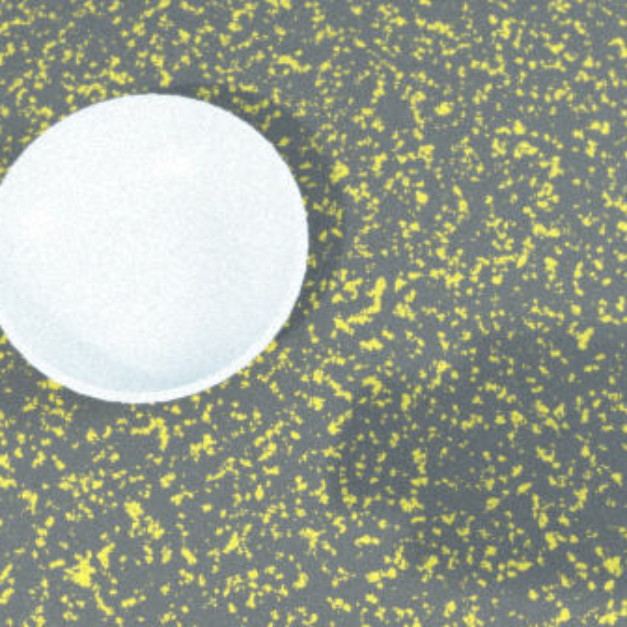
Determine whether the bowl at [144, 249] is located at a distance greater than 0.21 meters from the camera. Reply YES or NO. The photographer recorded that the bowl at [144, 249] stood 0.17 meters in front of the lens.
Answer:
NO
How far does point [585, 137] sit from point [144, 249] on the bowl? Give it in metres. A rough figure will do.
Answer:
0.12 meters
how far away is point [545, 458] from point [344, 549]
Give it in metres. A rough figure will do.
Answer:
0.05 meters
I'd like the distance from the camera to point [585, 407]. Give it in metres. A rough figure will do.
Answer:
That's 0.17 meters.
